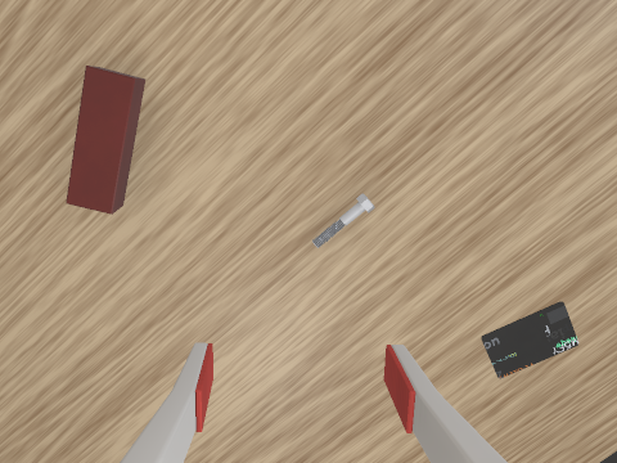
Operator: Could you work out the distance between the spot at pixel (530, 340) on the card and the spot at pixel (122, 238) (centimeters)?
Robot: Somewhere around 40.9 centimetres.
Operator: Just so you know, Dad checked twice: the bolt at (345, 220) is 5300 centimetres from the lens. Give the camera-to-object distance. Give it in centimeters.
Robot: About 44.9 centimetres, going by the photo. Is 5300 centimetres a typo?
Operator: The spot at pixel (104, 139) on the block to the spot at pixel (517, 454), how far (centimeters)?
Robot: It's about 52.3 centimetres.
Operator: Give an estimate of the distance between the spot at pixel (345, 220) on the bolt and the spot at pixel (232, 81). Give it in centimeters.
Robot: Around 15.6 centimetres, point to point.
